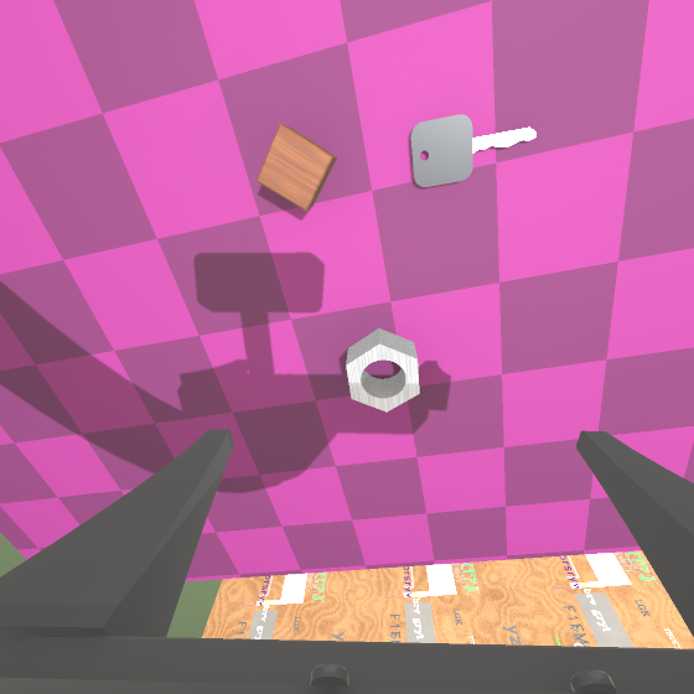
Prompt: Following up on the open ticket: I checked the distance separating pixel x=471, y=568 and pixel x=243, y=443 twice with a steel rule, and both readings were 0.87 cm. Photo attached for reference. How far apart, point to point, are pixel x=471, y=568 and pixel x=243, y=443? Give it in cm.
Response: Roughly 51.4 cm. The 0.87 cm figure must have the wrong number or unit.

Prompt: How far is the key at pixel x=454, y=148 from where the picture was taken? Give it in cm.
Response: 16.4 cm

